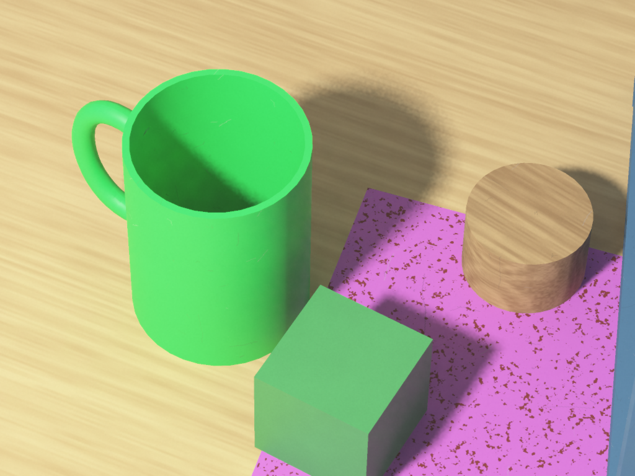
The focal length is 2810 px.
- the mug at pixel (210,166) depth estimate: 47.8in.
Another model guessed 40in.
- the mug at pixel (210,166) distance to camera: 47.8in.
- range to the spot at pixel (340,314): 45.6in.
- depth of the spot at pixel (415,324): 48in.
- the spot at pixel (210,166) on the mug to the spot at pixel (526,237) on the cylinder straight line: 5.5in.
